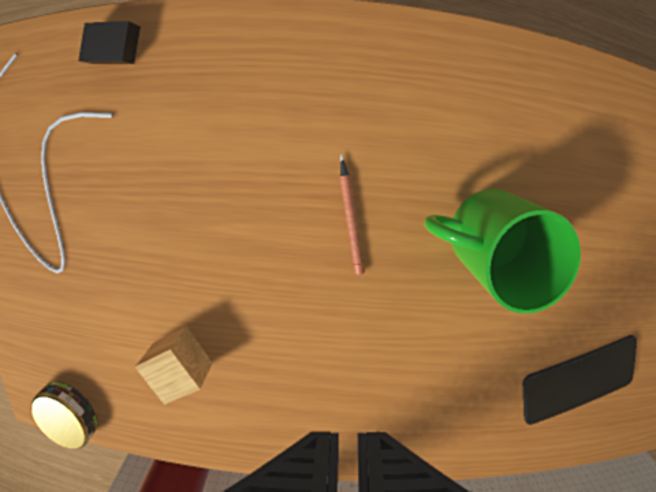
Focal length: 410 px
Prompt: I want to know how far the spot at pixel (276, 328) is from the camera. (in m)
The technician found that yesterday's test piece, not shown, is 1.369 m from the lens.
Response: ~0.384 m

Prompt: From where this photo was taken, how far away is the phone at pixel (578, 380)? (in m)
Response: ~0.392 m

